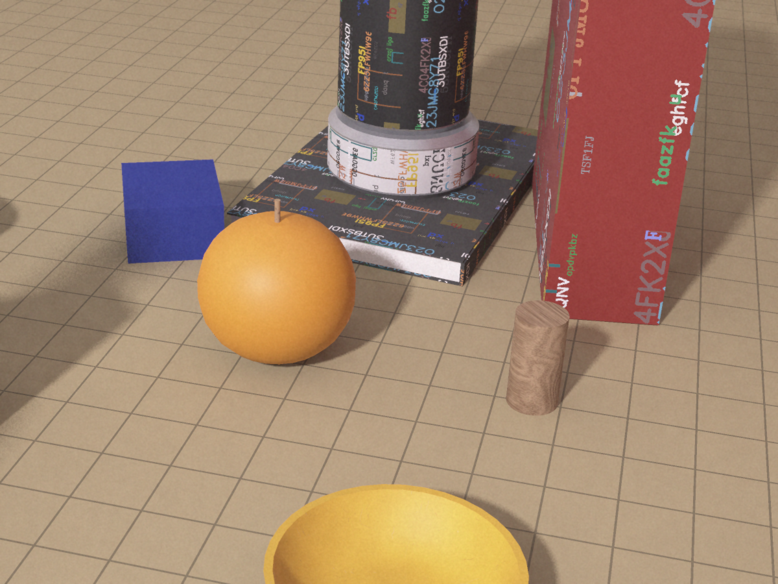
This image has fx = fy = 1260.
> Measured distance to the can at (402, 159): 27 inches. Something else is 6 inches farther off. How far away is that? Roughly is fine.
33 inches.
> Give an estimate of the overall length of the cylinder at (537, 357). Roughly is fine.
2 inches.
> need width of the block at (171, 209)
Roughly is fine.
2 inches.
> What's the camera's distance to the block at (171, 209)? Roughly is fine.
25 inches.
